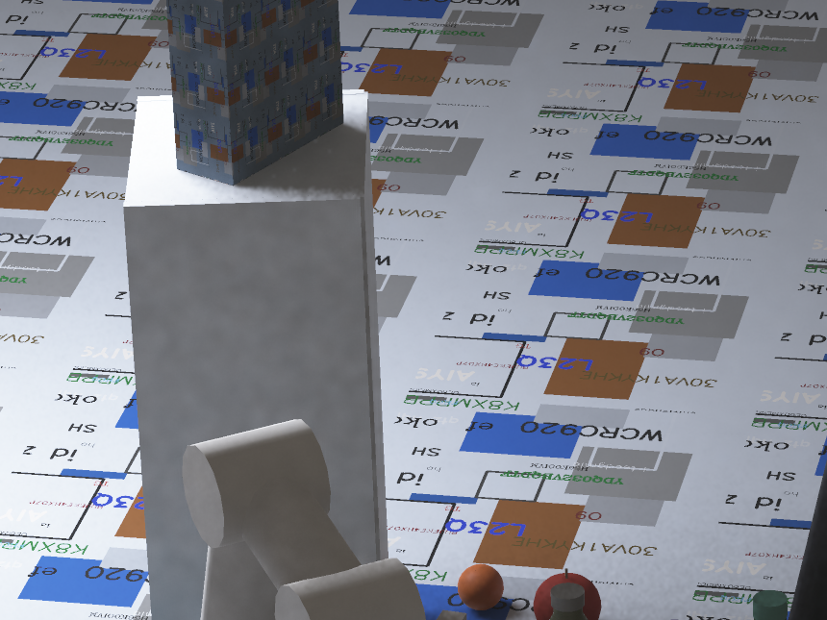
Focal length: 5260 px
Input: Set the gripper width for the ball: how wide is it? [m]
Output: The width across the ball works out to 0.04 meters.
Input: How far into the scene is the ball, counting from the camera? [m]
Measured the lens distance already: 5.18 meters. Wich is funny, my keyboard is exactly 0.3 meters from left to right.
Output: Measured from the camera, the ball is 5.18 meters away.
